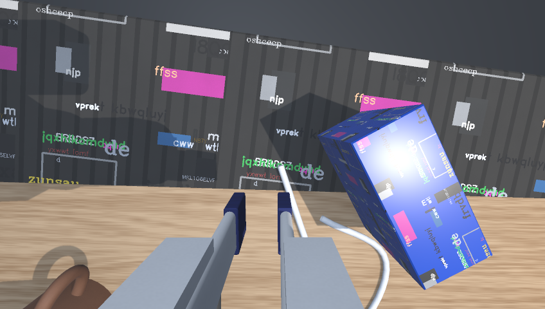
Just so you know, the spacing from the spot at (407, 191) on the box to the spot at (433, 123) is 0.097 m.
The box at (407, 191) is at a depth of 0.114 m.
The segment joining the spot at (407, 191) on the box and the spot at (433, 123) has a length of 0.097 m.
